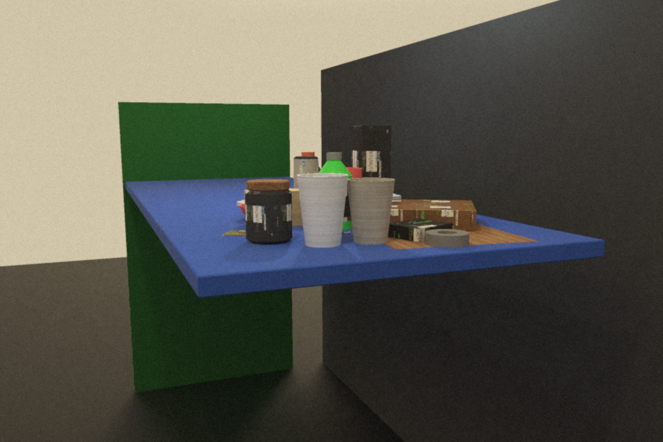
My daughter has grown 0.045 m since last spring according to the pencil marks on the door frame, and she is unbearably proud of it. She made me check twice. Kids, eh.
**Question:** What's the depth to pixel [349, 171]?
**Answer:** approx. 1.243 m

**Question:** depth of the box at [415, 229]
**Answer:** approx. 0.986 m

